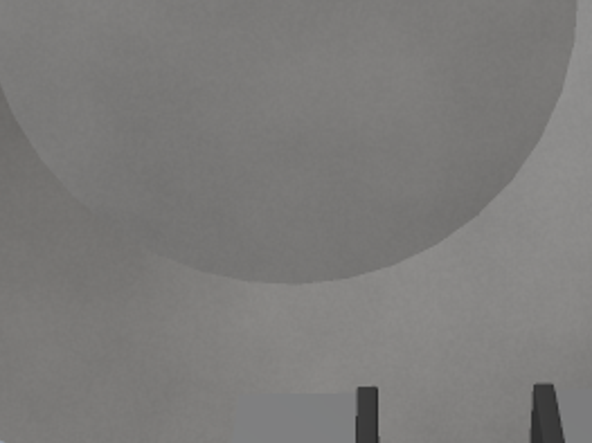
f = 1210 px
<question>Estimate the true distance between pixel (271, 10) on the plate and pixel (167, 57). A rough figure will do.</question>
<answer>About 2 centimetres.</answer>
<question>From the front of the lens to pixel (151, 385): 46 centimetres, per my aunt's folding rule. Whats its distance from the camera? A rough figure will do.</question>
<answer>46 centimetres.</answer>
